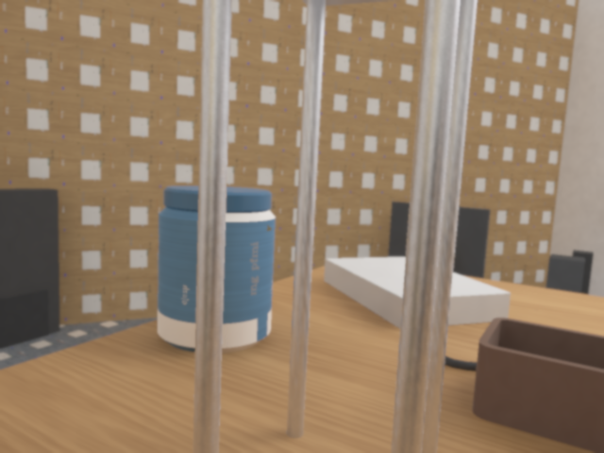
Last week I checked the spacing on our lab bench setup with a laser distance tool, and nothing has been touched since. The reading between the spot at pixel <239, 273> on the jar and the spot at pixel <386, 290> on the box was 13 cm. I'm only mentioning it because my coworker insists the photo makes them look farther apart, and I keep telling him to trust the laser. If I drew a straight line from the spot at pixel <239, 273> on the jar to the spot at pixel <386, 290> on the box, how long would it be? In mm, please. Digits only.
130

